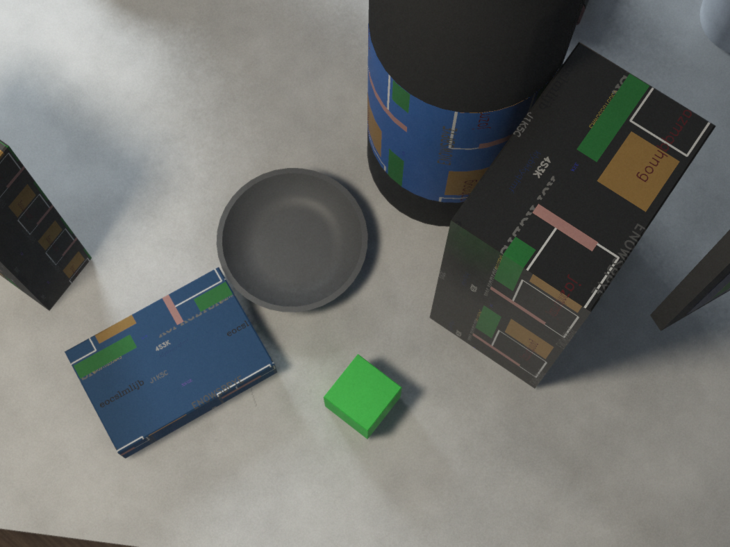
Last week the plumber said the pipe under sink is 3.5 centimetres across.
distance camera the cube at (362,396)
61.6 centimetres.
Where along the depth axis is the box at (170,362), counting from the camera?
62.8 centimetres.
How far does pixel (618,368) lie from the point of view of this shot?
64.9 centimetres.
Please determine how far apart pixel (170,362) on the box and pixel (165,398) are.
1.8 centimetres.
